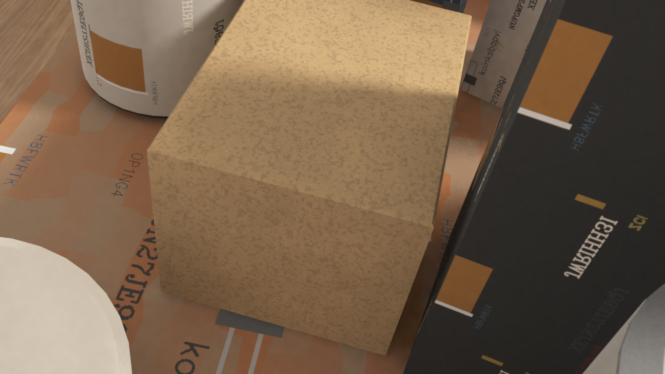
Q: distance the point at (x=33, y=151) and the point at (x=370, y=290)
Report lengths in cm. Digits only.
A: 14.9
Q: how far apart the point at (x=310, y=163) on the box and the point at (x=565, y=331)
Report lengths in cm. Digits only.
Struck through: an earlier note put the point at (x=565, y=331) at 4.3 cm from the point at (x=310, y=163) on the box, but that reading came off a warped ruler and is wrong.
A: 7.8
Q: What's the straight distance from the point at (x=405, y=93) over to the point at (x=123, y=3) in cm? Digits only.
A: 10.8
